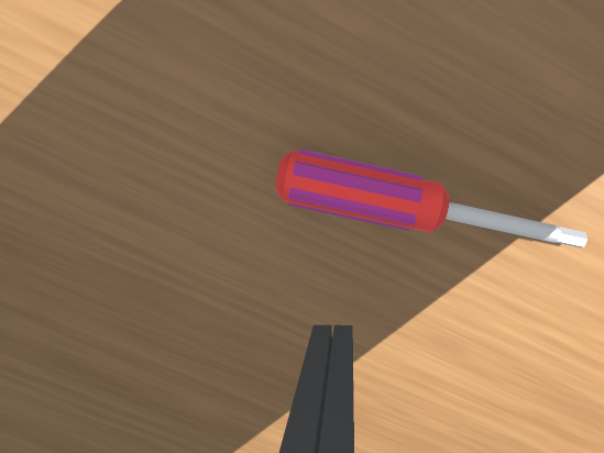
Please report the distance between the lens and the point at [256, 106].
0.172 m

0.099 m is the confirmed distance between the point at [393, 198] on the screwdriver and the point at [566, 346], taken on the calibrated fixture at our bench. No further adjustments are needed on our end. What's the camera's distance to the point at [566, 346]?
0.193 m

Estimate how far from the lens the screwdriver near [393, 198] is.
0.161 m

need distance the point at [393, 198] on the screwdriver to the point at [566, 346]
0.099 m

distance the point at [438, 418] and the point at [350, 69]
0.145 m

